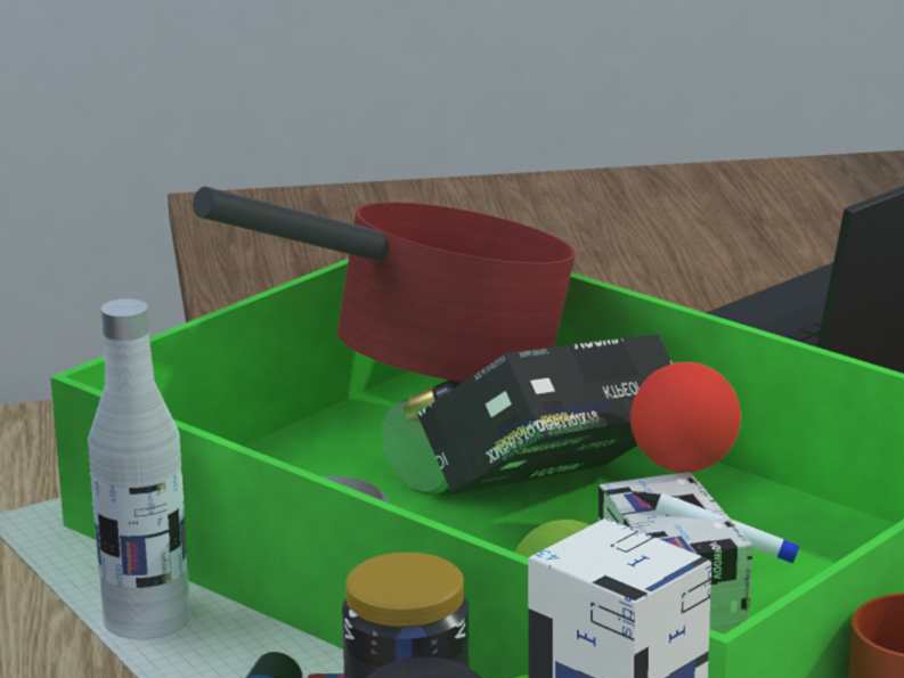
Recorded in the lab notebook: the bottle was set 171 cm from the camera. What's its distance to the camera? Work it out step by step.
Depth = 171.0 cm (from the question)
No estimate is needed, so the answer is 171.0 cm.
